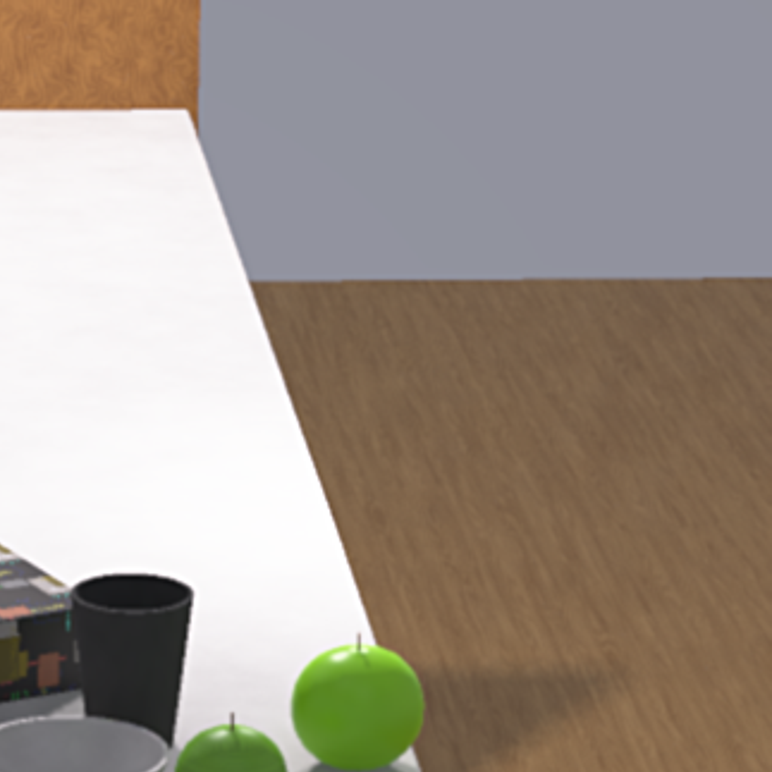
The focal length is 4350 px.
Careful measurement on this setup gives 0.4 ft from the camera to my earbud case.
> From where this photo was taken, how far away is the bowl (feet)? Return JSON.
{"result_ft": 8.3}
